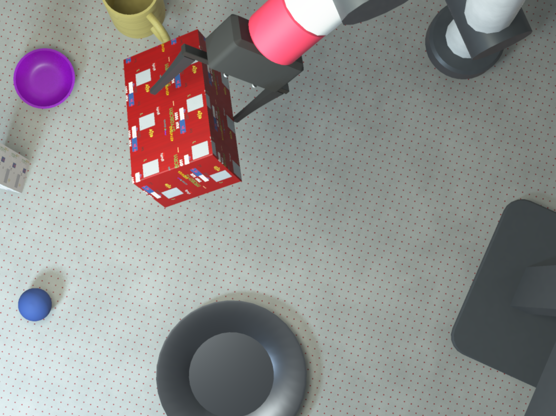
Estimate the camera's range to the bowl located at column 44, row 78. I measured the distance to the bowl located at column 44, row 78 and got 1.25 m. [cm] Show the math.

Depth = 125.0 cm (from the question)
No estimate is needed, so the answer is 125.0 cm.
